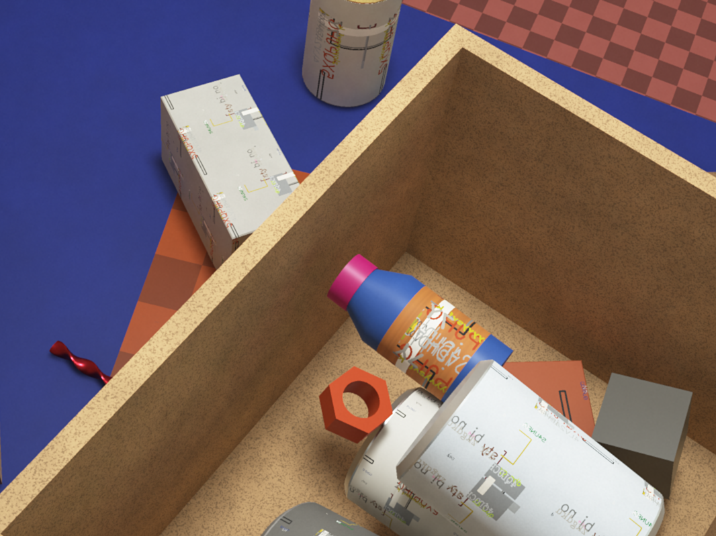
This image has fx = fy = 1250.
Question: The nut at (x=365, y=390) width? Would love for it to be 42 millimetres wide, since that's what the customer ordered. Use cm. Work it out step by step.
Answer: Distance ≈ 65.0 cm
Edge pixels: (325, 428), (385, 381)
Apparent size = √((385 − 325)² + (428 − 381)²) = 76 px
Actual size = distance × apparent size / focal length = 65.0 × 76 / 1250 = 4.0 cm
